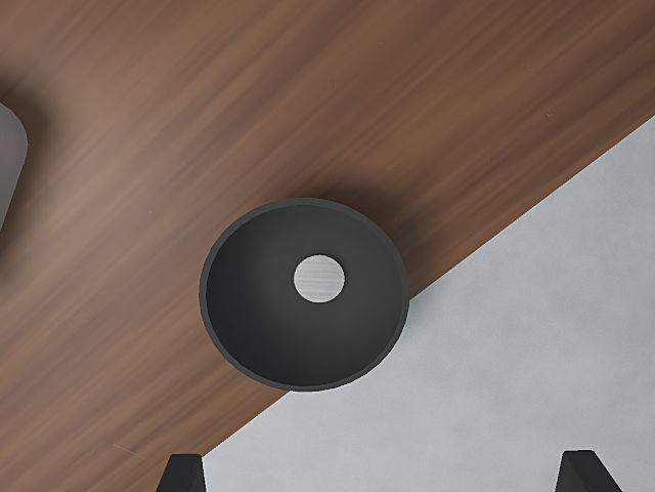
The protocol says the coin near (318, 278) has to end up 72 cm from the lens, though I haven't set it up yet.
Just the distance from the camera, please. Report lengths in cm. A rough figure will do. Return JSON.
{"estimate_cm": 22}

